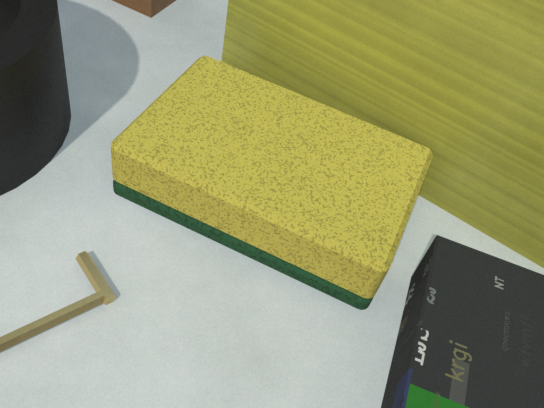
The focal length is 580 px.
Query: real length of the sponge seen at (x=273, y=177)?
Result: Approx. 10 cm
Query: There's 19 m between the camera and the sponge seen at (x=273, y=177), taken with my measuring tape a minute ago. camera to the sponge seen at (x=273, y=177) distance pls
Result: I think there's been a mix-up: it looks like 19 cm, not 19 m.
